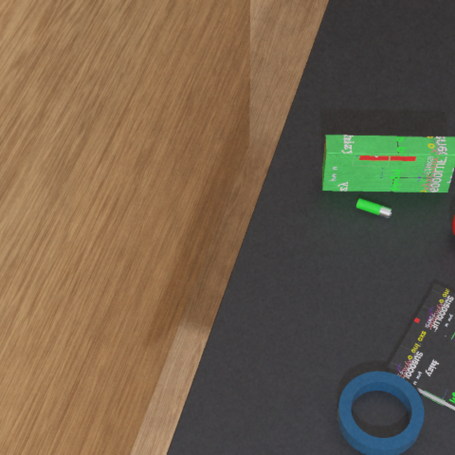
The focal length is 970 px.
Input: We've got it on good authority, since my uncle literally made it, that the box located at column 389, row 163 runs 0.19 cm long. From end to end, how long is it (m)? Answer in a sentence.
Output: It looks closer to 0.19 m, so I'd double-check that 0.19 cm.
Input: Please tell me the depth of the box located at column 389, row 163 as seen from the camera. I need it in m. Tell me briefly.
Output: Roughly 1.38 m.
